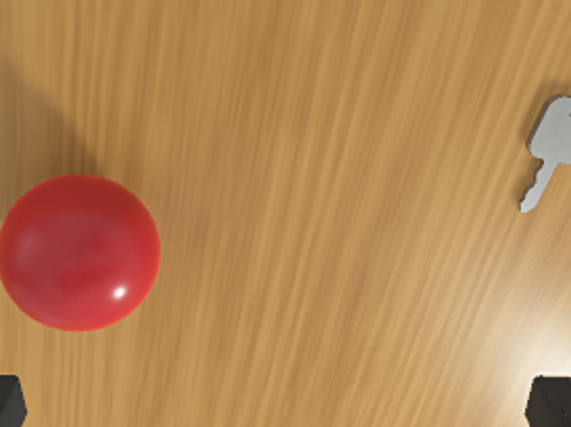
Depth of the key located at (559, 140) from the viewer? 210 mm
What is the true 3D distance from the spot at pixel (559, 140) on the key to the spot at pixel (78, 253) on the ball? 150 mm
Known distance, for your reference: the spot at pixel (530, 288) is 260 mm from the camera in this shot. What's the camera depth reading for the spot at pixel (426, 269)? 246 mm
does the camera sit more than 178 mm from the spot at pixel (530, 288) Yes
